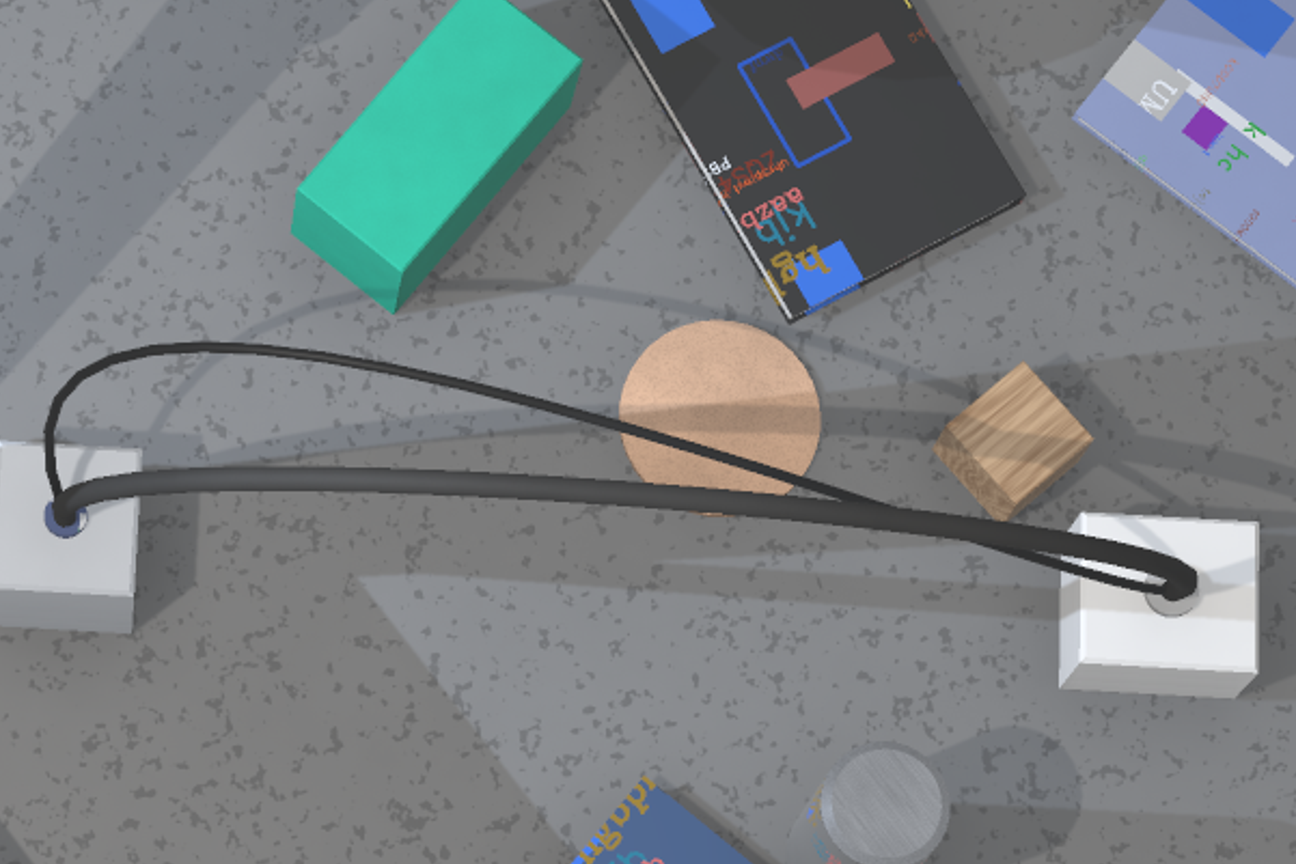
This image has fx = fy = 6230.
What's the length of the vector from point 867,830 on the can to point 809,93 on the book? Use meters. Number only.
0.37
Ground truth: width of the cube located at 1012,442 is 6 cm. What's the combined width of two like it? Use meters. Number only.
0.12
